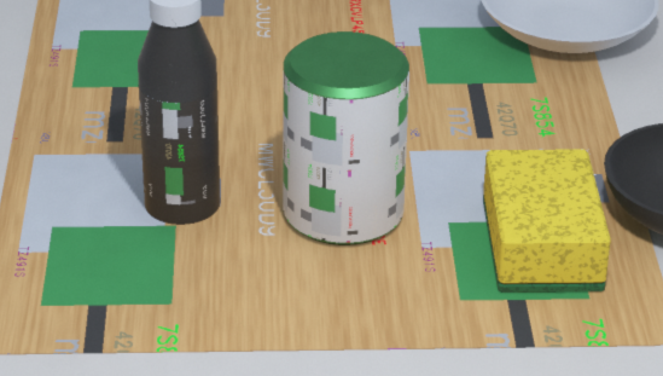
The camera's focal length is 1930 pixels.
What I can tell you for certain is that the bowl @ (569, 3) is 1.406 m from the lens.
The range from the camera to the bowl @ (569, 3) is 1.406 m.
